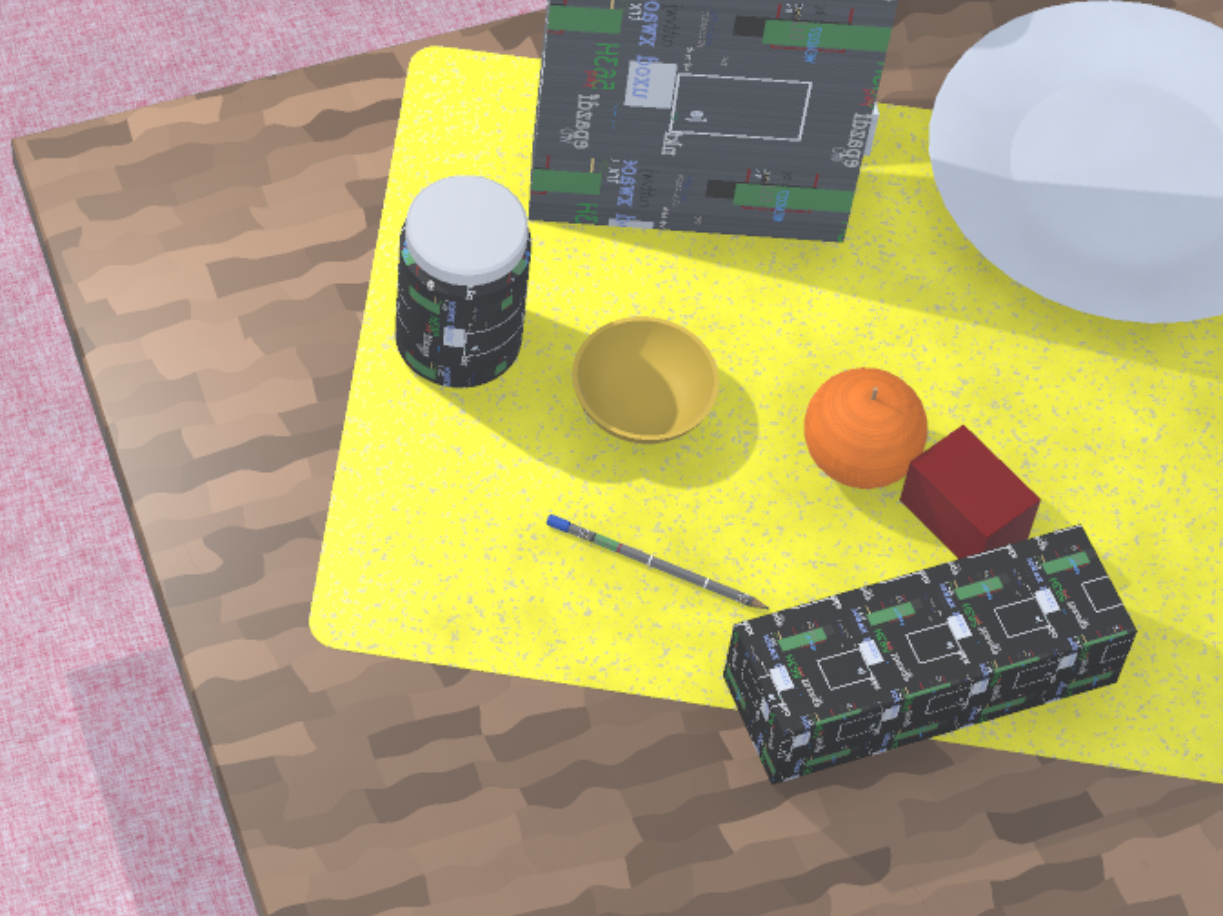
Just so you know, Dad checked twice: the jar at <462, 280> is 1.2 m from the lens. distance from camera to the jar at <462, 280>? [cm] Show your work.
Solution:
Distance from the camera ≈ 120.0 cm (given)
Answer: 120.0 cm
